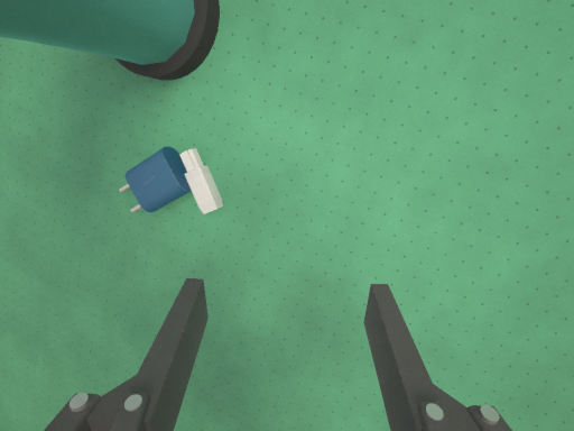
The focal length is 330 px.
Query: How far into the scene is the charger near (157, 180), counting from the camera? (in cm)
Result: 24.8
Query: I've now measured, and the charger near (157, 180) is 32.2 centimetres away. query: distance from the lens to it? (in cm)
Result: 32.2
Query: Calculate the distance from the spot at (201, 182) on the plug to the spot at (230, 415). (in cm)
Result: 29.4
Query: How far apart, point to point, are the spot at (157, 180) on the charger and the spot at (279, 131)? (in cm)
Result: 12.9
